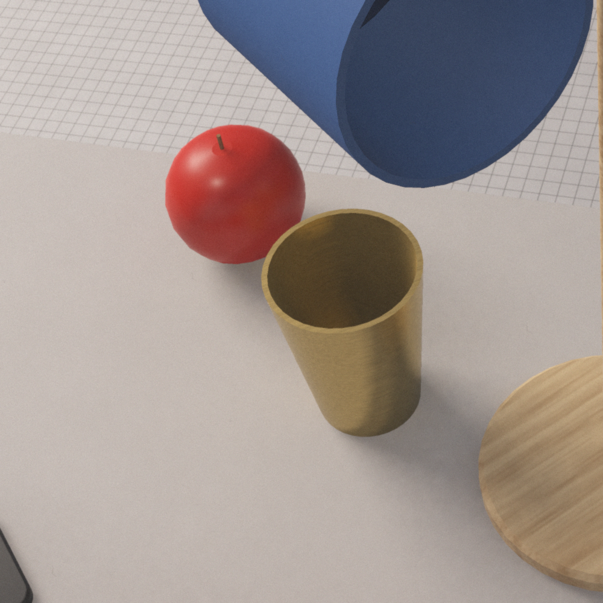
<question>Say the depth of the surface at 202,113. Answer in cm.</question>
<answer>224.1 centimeters</answer>
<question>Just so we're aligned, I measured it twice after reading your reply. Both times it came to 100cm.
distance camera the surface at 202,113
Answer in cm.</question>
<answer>100 centimeters</answer>
